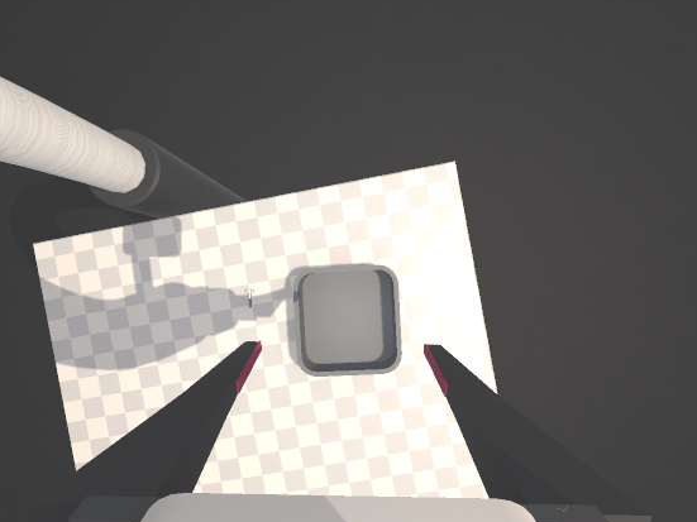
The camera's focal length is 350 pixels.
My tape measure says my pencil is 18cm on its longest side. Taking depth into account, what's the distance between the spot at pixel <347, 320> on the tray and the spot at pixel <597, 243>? 105.3cm.
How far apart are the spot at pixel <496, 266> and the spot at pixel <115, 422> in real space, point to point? 104.2cm.
